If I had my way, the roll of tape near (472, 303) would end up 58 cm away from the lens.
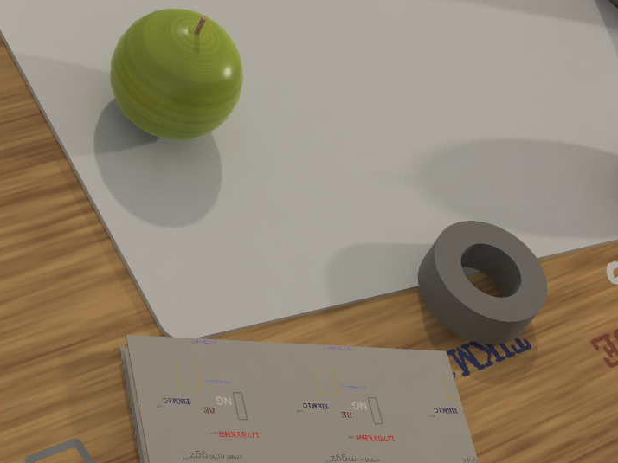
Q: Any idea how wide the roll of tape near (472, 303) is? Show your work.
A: Distance from the camera ~ 92.8 cm
Endpoints: (432, 245), (531, 319)
Size in the image = sqrt((531 - 432)**2 + (319 - 245)**2) = 124 px
Focal length ~ 1960 px
True size = distance from the camera * size in the image / focal length = 92.8 * 124 / 1960 = 5.9 cm
